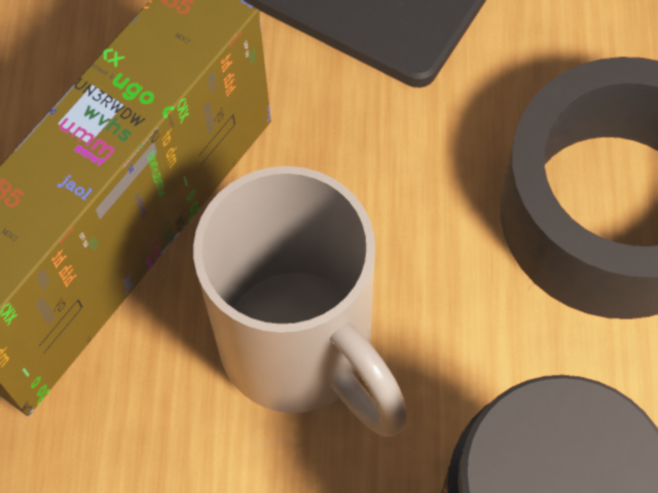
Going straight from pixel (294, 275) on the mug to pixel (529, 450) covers 0.177 meters.
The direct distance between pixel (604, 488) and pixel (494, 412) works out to 0.042 meters.
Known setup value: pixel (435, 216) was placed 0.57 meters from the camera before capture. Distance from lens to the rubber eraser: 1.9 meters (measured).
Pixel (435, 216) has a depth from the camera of 0.57 meters.
